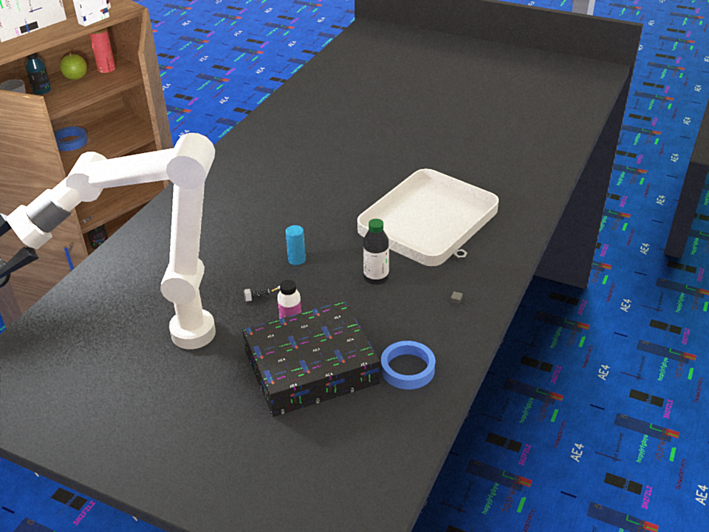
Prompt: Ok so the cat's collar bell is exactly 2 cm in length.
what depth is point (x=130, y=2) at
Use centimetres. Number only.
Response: 245

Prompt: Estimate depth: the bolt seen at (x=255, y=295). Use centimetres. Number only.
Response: 167

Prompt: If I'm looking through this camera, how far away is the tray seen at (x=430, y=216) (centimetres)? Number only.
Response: 189

